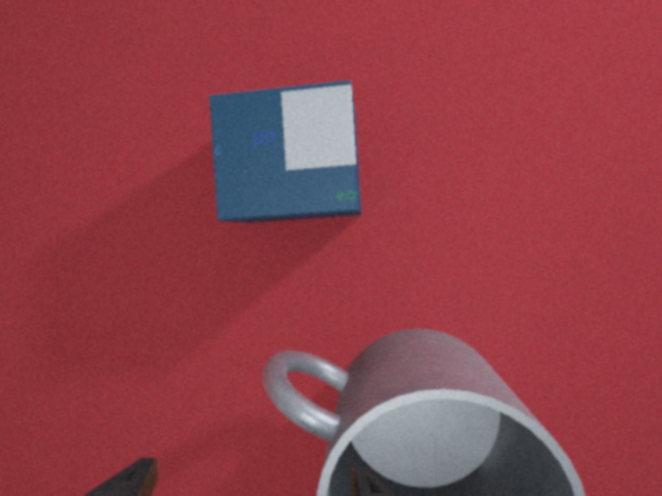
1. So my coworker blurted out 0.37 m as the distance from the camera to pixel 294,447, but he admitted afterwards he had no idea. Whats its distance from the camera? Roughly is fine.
0.3 m, roughly.
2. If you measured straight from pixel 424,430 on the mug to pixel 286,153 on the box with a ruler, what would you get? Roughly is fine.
roughly 0.16 m
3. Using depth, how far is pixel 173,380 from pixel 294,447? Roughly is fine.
The distance is about 0.08 m.
